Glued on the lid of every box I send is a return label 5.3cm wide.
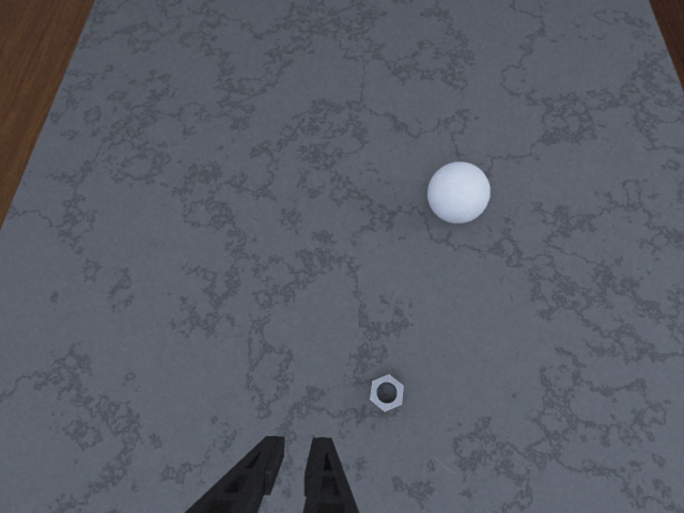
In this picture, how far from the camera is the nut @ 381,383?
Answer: Depth: 35.6cm.
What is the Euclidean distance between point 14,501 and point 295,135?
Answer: Just about 41.6cm.
